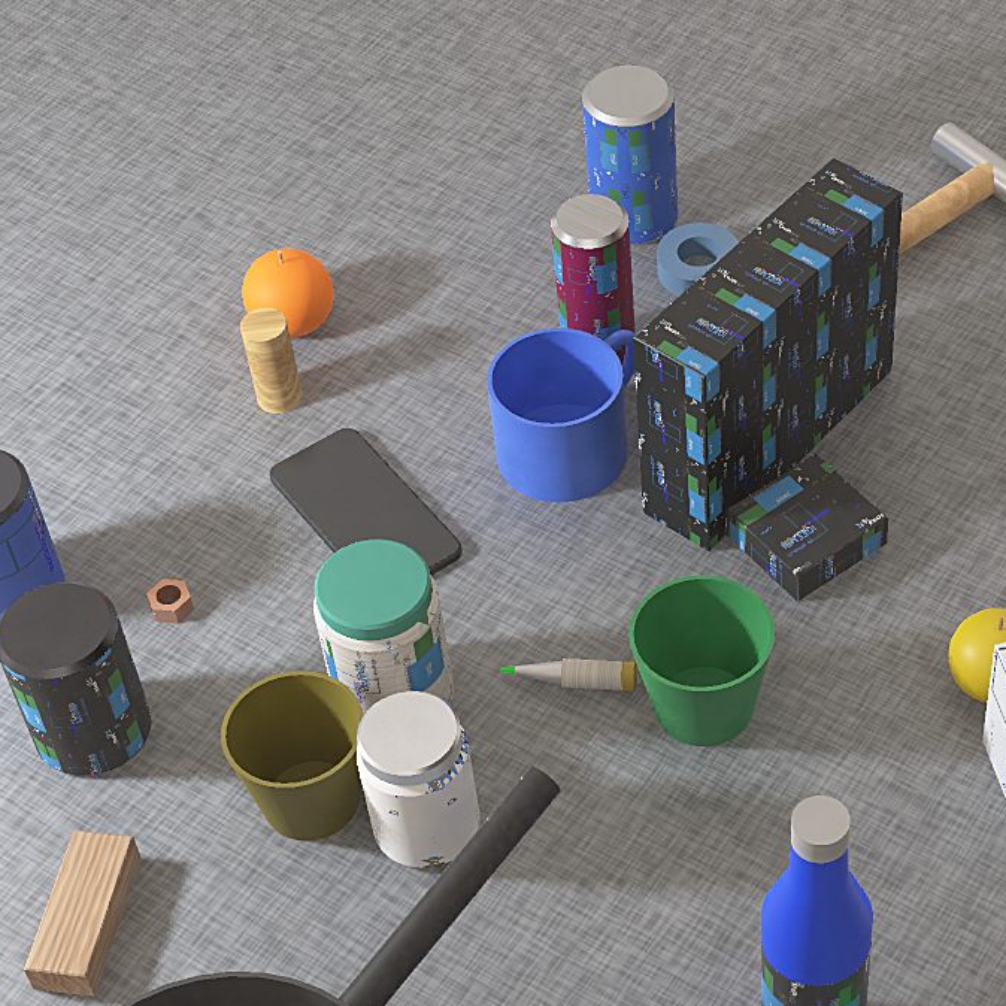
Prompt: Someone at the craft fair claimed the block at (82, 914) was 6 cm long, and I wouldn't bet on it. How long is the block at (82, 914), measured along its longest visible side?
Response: 10 cm.

